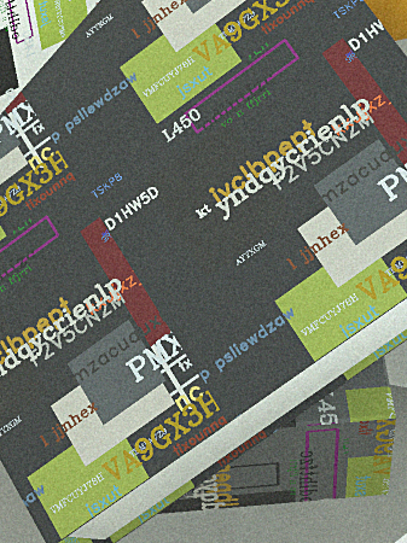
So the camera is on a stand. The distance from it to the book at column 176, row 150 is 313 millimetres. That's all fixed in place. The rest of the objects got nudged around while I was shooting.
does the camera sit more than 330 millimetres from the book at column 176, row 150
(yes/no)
no
